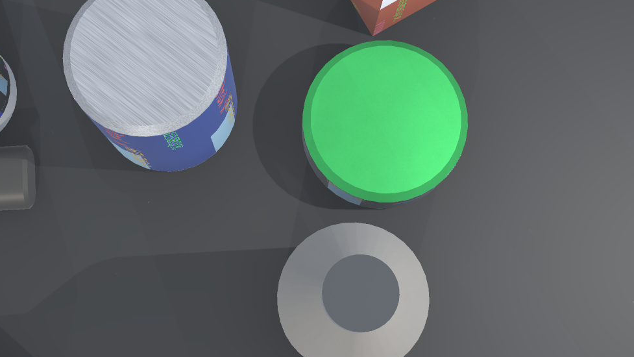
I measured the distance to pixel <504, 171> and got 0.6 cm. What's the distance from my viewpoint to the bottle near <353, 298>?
The camera is 0.426 m from the bottle near <353, 298>.
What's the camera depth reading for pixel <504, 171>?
It looks closer to 0.597 m, so I'd double-check that 0.6 cm.
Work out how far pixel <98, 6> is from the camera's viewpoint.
Estimated at 0.491 m.
